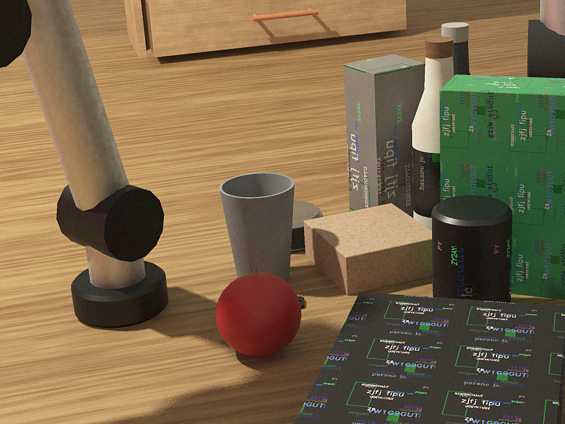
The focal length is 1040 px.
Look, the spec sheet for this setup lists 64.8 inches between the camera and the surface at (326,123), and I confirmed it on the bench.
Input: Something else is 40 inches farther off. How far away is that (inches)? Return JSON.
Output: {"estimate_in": 104.8}
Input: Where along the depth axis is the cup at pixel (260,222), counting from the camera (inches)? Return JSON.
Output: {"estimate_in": 41.4}
